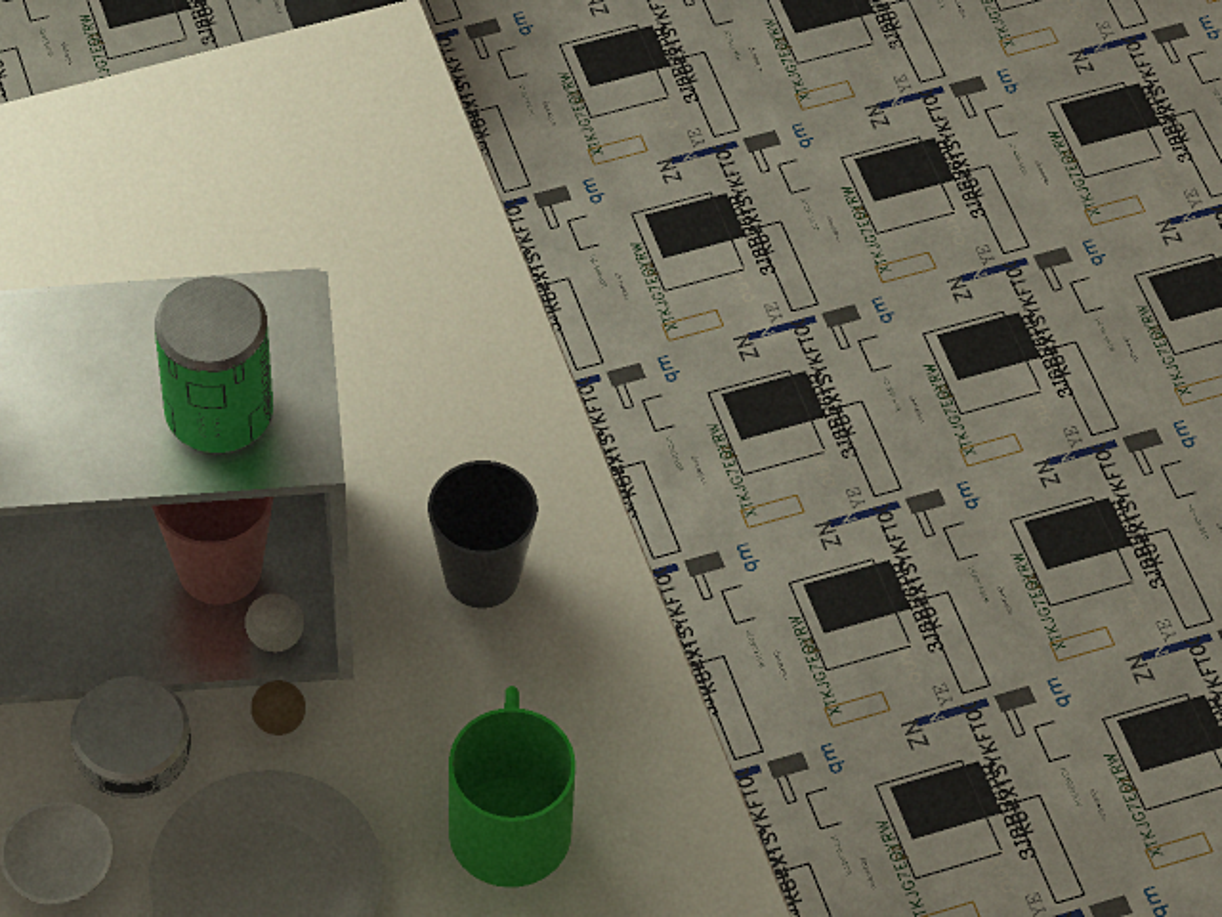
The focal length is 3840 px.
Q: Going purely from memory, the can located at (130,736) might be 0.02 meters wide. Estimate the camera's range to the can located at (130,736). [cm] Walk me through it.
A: Real size ≈ 8.4 cm
Endpoints: (71, 737), (189, 737)
Size in pixels = 189 - 71 = 118 px
Distance from the camera = focal length * real size / size in pixels = 3840 * 8.4 / 118 = 273.4 cm
